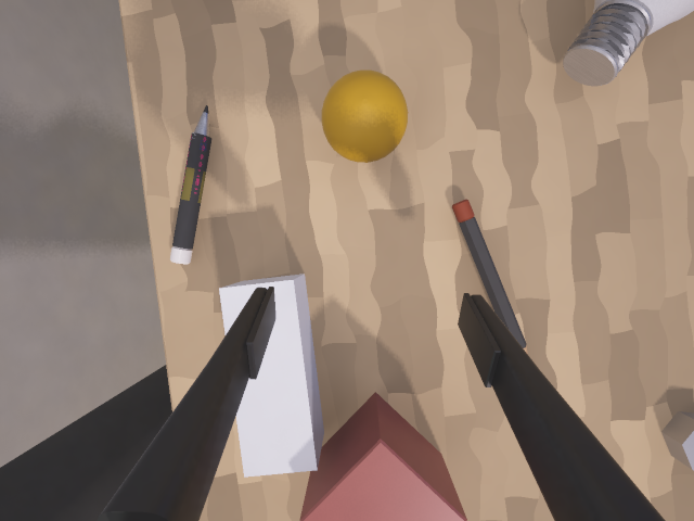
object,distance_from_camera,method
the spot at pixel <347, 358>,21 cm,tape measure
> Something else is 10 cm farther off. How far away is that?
31 cm
